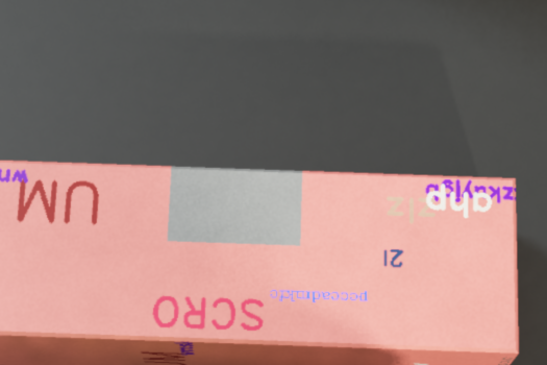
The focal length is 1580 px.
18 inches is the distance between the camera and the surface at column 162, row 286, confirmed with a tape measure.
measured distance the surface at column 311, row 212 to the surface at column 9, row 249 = 3 inches.
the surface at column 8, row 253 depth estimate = 18 inches.
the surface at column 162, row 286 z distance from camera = 18 inches.
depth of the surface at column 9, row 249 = 18 inches.
